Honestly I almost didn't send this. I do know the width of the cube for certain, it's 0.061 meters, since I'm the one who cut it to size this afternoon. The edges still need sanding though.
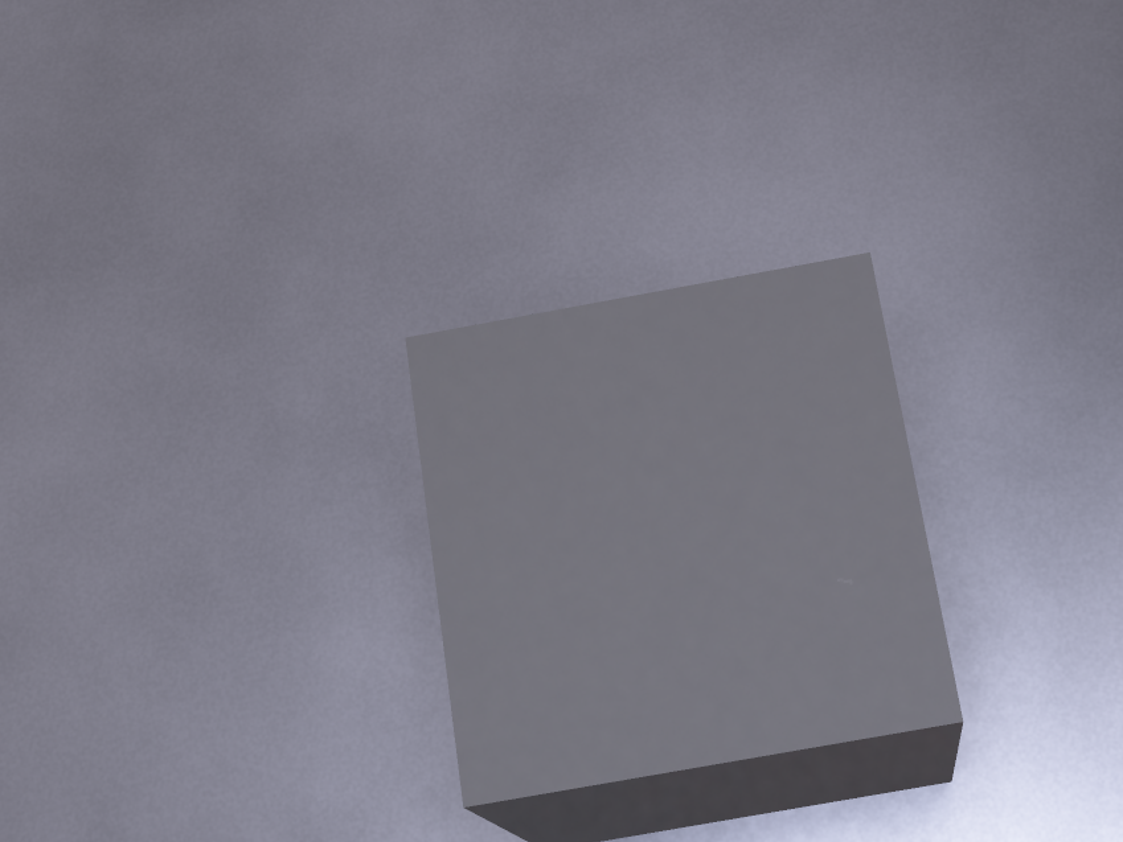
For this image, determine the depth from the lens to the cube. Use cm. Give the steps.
Actual size ≈ 6.1 cm (your figure)
Edge pixels: (438, 602), (921, 515)
Size in pixels = sqrt((921 - 438)^2 + (602 - 515)^2) = 491 px
Focal length ≈ 2090 px
Distance from the camera = focal length * actual size / size in pixels = 2090 * 6.1 / 491 = 26.0 cm
